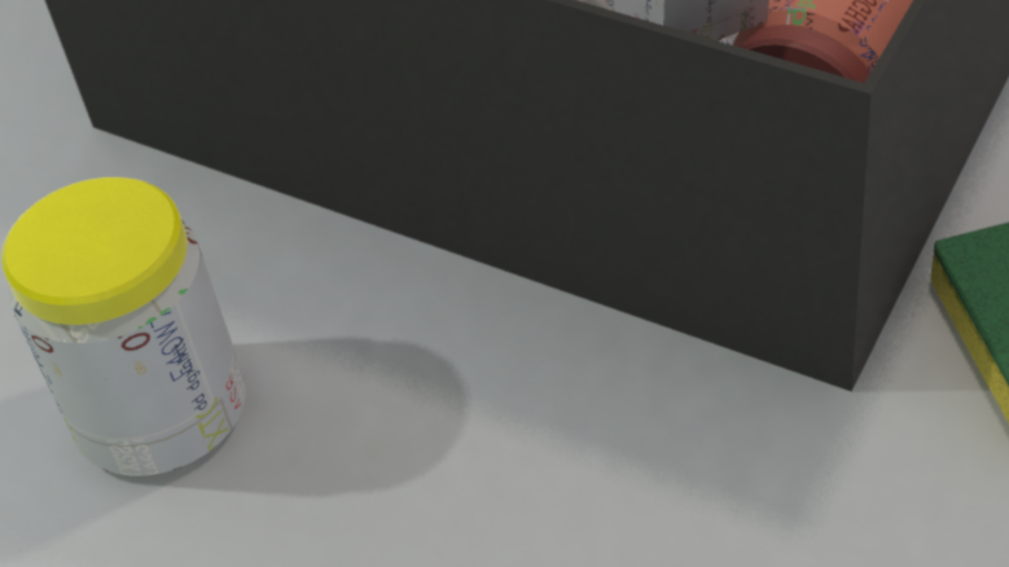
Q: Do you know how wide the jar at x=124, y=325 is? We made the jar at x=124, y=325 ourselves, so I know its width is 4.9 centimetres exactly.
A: 4.9 centimetres
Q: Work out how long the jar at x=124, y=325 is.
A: 8.7 centimetres
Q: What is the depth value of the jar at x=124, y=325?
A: 44.5 centimetres
